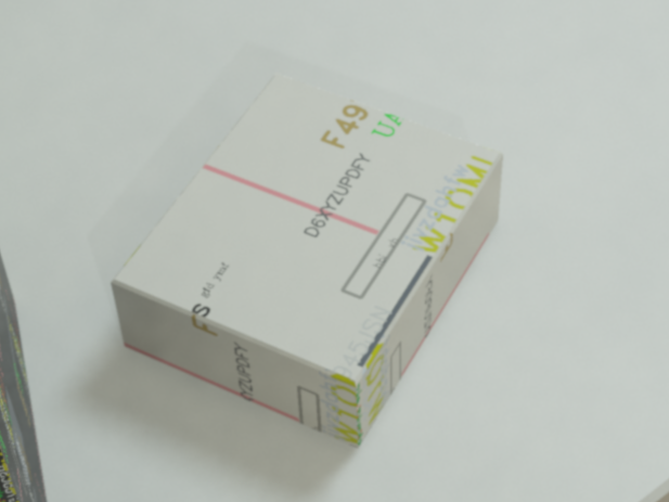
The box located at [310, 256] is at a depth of 39.4cm.
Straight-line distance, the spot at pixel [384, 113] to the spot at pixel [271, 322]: 7.5cm.
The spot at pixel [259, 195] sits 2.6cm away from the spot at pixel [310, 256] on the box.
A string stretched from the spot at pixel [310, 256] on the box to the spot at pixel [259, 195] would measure 2.6cm.
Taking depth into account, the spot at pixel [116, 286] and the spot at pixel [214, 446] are 4.9cm apart.
